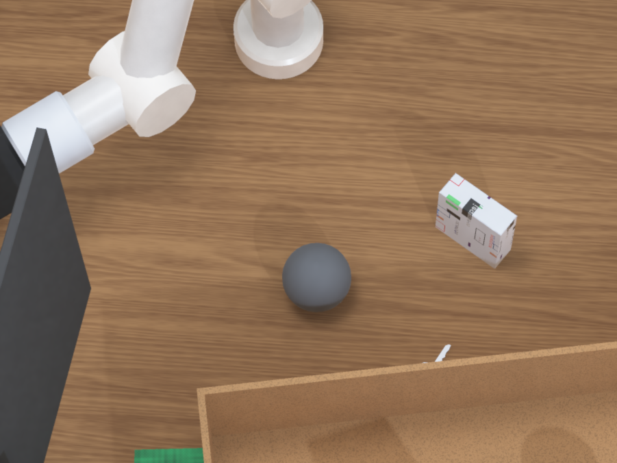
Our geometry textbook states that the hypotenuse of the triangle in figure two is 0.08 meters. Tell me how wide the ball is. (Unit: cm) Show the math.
Depth ≈ 197.2 cm
Edges: (292, 301), (341, 253)
Apparent span = √((341 - 292)² + (301 - 253)²) = 69 px
Focal length ≈ 2070 px
True span = depth × apparent span / focal length = 197.2 × 69 / 2070 = 6.6 cm
